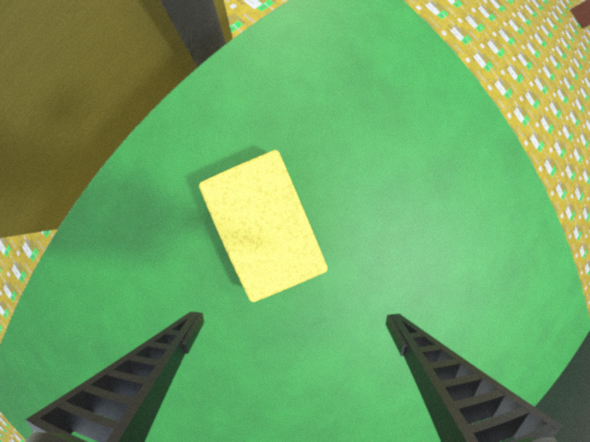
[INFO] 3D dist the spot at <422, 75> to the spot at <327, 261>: 0.21 metres
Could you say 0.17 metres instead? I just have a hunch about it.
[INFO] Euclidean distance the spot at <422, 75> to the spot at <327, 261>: 0.21 metres
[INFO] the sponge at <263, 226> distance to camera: 0.22 metres
